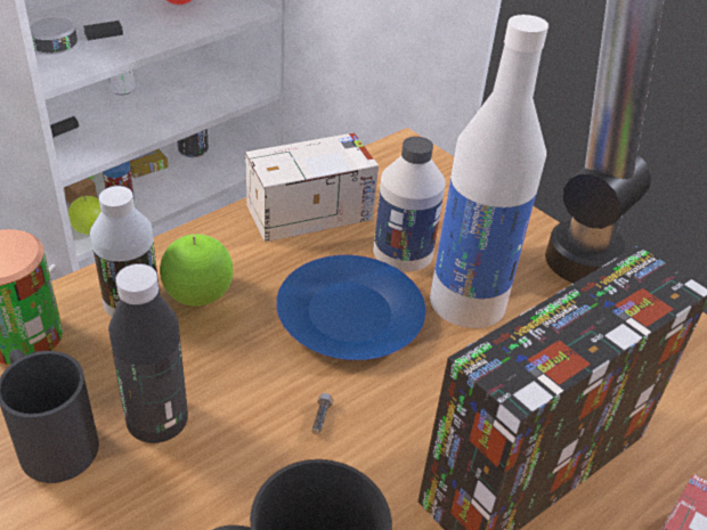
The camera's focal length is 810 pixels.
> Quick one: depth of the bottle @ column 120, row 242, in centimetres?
72.5 centimetres
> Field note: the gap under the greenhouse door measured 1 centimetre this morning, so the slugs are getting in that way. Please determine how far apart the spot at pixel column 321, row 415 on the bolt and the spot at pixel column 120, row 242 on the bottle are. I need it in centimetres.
23.8 centimetres
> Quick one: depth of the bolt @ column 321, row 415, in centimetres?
70.8 centimetres
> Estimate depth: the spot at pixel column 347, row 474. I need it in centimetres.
55.3 centimetres
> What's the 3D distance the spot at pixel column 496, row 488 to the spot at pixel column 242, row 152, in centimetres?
141.3 centimetres
